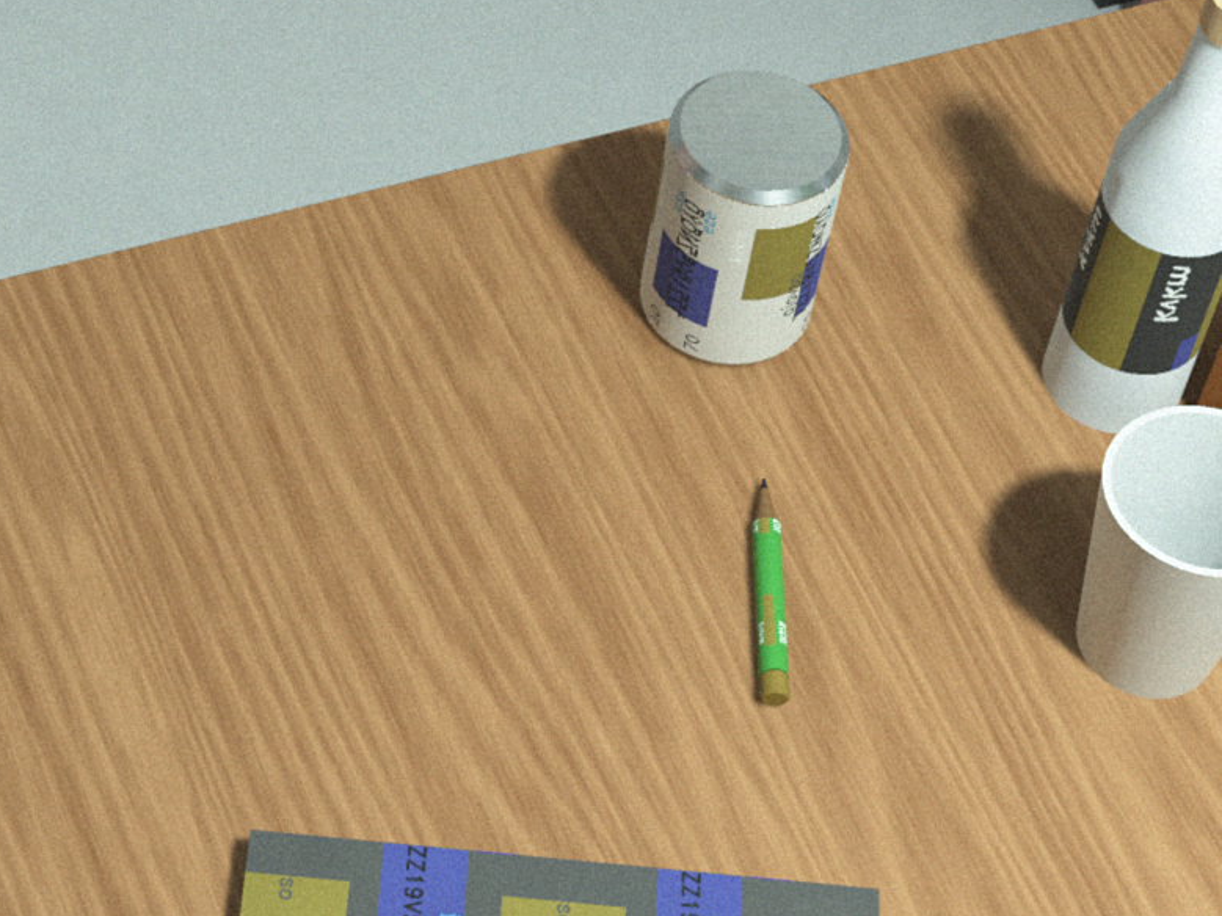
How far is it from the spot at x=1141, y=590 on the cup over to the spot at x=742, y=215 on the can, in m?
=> 0.22 metres
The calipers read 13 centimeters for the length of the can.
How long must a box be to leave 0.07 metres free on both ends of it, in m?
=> 0.27 metres
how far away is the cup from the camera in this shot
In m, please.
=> 1.35 metres
